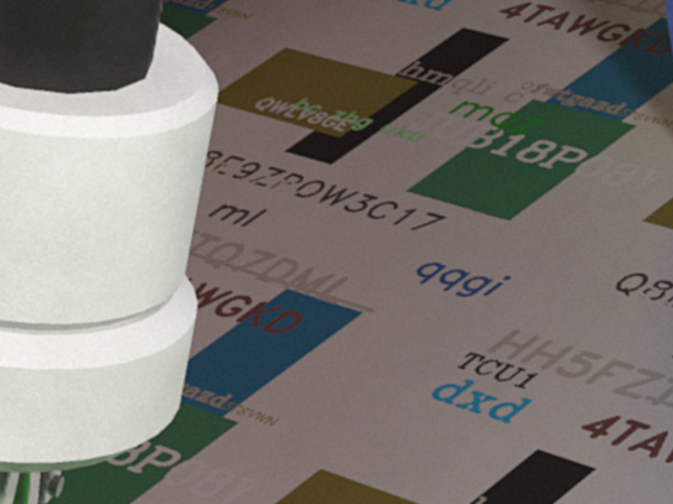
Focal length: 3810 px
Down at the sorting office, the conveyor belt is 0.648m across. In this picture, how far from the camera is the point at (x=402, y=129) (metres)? about 1.176m
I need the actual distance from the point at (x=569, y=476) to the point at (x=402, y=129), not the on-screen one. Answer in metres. about 0.208m
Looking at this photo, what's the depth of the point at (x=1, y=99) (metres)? about 0.701m
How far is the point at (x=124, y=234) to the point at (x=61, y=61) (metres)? about 0.035m
